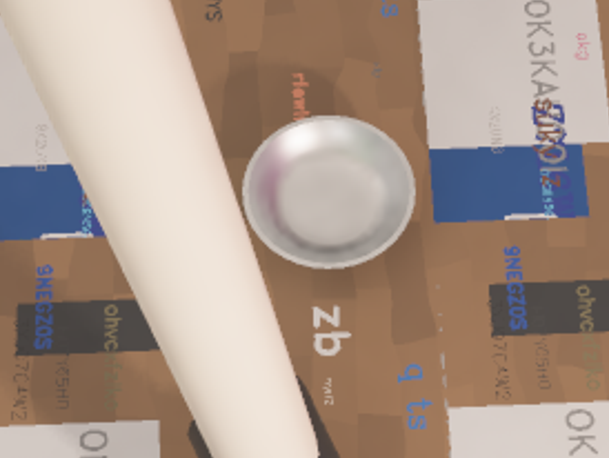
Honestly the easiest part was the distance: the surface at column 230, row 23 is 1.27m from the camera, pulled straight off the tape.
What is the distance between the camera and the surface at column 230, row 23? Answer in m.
The depth at the surface at column 230, row 23 is 1.27m.
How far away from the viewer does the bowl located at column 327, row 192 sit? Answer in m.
Along the camera's viewing axis, the bowl located at column 327, row 192 is 1.21m out.
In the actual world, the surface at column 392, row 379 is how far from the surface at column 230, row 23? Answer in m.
Taking depth into account, the surface at column 392, row 379 and the surface at column 230, row 23 are 0.24m apart.
